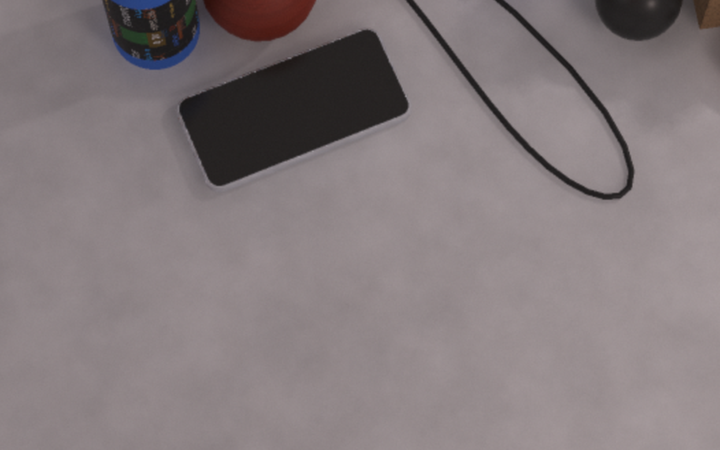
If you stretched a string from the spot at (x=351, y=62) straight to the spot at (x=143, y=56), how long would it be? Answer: 13 centimeters.
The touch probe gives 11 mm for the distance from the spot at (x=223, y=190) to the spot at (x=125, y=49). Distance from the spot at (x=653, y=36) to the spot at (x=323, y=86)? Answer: 22 centimeters.
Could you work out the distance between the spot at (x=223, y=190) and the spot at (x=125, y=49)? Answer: 11 mm can't be right. It looks like about 11 centimeters.
